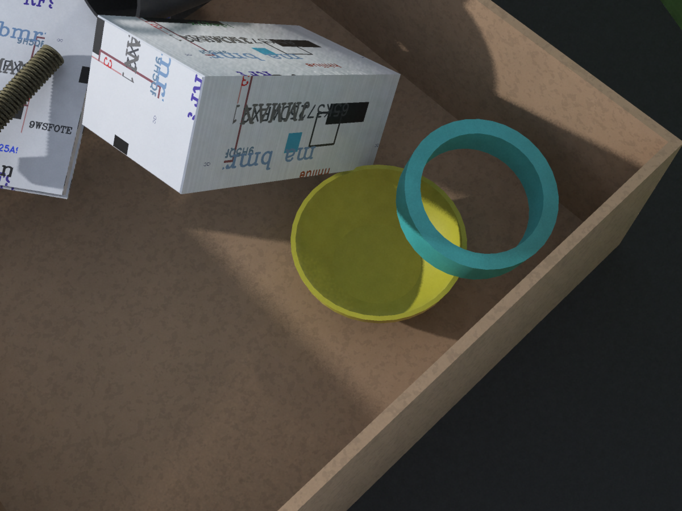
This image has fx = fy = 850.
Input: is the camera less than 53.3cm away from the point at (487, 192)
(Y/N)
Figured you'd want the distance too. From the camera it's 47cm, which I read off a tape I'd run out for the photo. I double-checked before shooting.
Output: Y
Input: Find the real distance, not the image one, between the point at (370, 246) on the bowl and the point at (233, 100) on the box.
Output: 13cm
